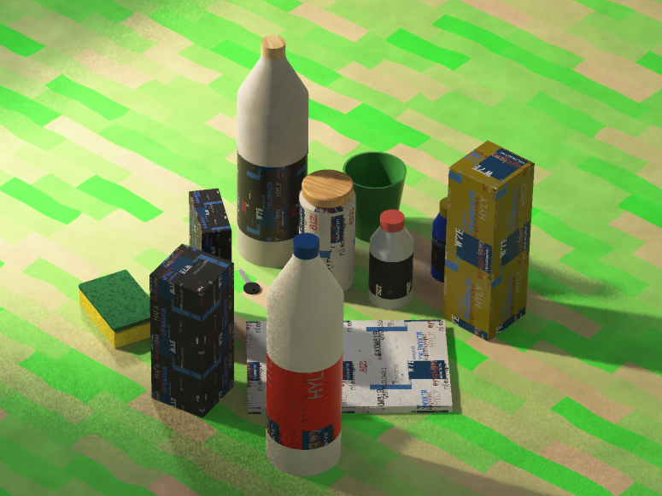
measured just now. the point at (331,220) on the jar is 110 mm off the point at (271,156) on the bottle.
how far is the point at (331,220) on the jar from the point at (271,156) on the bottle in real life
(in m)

0.11m.

